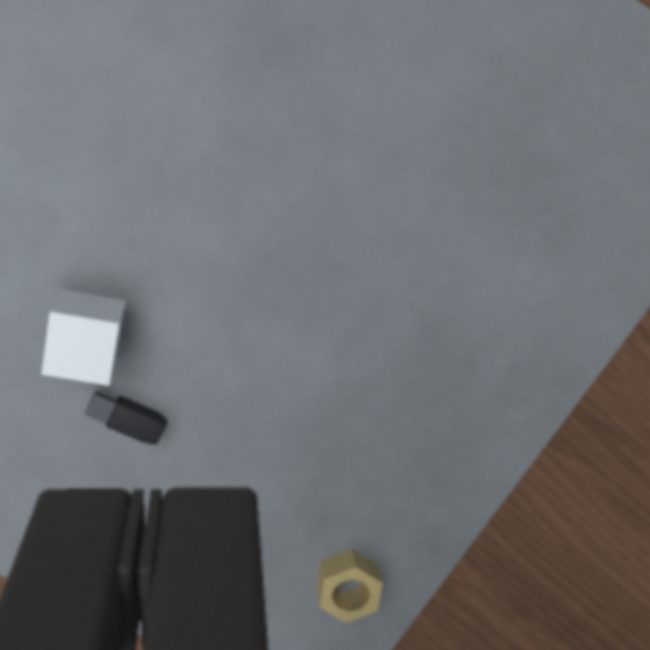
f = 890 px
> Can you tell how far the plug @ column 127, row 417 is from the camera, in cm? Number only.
44.7
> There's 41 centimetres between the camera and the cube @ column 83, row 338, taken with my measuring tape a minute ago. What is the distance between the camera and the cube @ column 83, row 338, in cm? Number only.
41
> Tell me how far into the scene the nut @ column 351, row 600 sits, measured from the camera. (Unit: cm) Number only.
51.1
